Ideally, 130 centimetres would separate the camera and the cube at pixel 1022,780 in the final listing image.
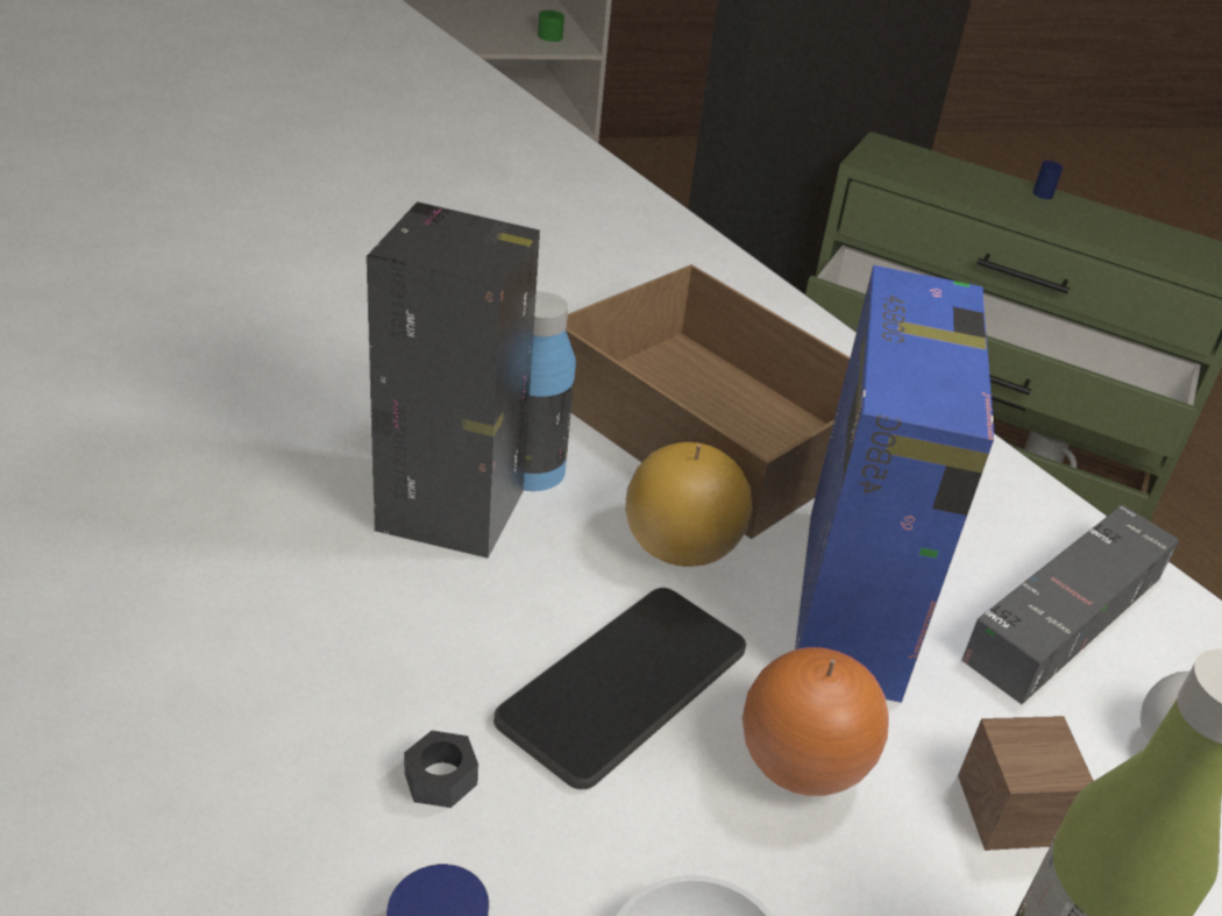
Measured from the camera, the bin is 94.1 centimetres away.
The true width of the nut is 3.5 centimetres.
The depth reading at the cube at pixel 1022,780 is 62.3 centimetres.
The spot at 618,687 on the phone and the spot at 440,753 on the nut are 10.2 centimetres apart.
